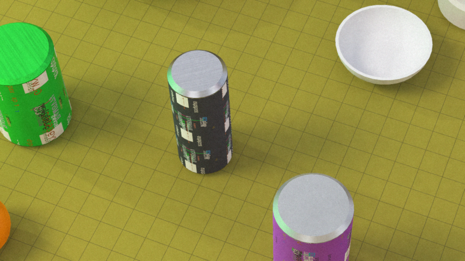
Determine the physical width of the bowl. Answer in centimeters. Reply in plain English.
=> It measures about 9.6 cm.
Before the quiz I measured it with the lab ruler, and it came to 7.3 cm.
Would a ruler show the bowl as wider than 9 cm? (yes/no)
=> No.
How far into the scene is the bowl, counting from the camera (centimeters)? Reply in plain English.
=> The camera is 84.4 cm from the bowl.
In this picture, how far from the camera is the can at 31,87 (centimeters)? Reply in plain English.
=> 74.5 cm from the camera.
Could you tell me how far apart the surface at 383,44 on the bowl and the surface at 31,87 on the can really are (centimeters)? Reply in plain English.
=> I get 28 cm.
